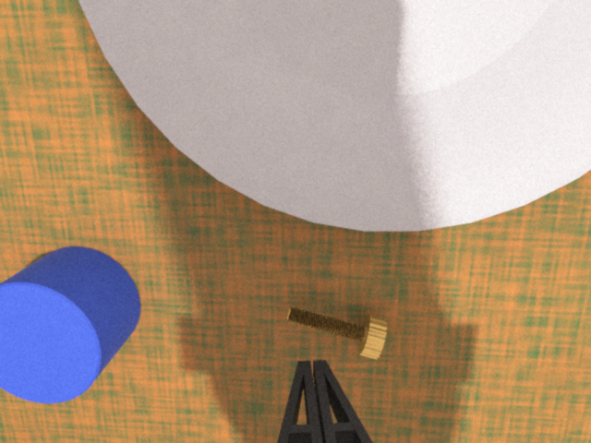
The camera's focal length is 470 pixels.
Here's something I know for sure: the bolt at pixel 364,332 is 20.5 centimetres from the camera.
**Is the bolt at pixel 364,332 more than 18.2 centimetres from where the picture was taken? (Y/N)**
Y

